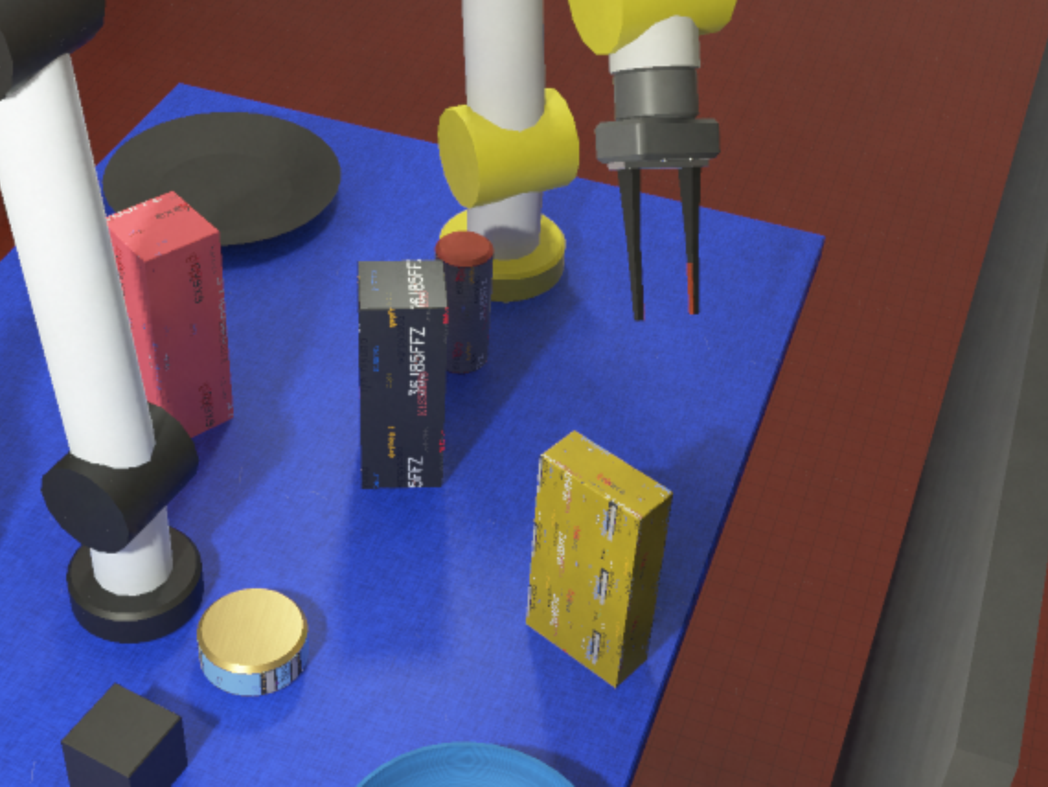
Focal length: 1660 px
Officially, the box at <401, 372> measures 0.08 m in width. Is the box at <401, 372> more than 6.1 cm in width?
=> yep
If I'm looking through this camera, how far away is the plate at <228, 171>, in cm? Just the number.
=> 203.4
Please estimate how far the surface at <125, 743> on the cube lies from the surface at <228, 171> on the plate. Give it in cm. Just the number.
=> 89.7
